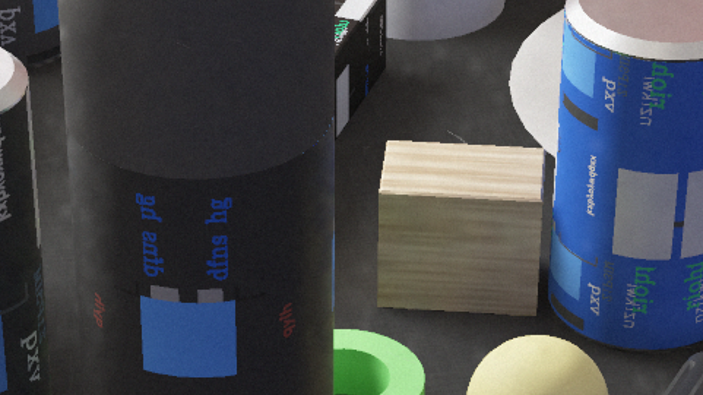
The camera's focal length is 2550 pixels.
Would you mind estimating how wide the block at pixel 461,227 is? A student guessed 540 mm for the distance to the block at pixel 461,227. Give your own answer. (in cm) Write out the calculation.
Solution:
Distance ≈ 88.2 cm
Edges: (378, 223), (539, 232)
Span in the image = √((539 − 378)² + (232 − 223)²) = 161 px
Real span = distance × span in the image / focal length = 88.2 × 161 / 2550 = 5.6 cm
